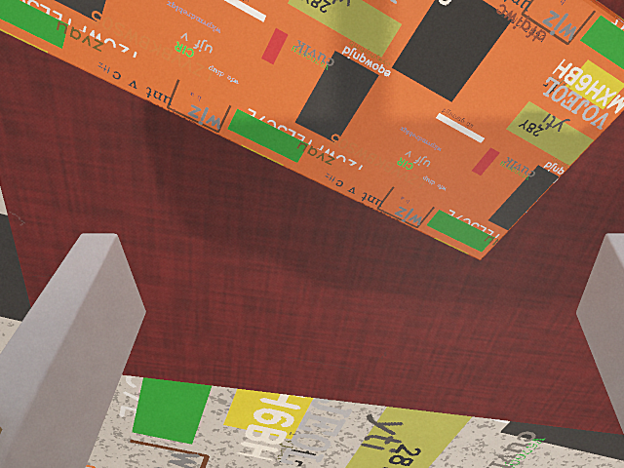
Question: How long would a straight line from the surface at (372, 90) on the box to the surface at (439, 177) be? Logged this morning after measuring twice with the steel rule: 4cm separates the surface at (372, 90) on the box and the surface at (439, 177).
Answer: 4cm.

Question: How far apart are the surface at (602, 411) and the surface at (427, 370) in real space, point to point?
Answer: 11.2cm.

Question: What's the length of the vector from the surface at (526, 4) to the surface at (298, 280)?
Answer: 15.7cm.

